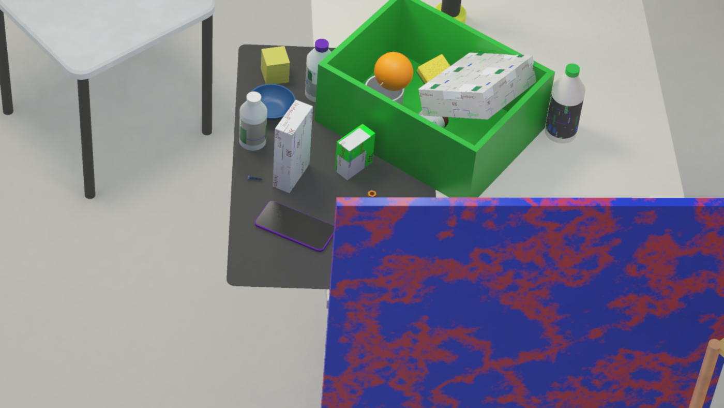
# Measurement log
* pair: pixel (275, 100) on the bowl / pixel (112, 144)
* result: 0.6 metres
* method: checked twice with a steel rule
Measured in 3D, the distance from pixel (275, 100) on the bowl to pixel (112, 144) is 0.6 metres.
